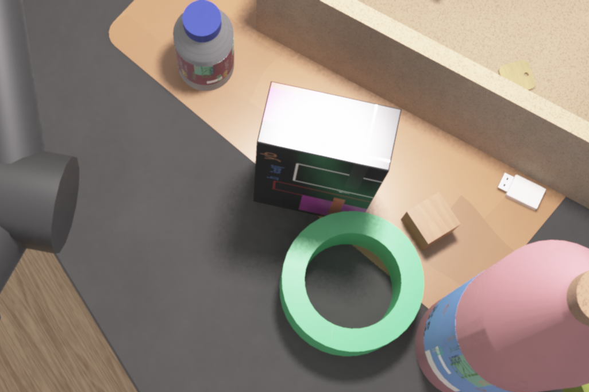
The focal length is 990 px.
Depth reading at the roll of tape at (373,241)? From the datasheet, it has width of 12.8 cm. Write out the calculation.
Actual size ≈ 12.8 cm, as given
Edge pixels: (288, 321), (411, 244)
Size in pixels = √((411 − 288)² + (321 − 244)²) = 145 px
Distance = focal length × actual size ÷ size in pixels = 990 × 12.8 ÷ 145 = 87.4 cm
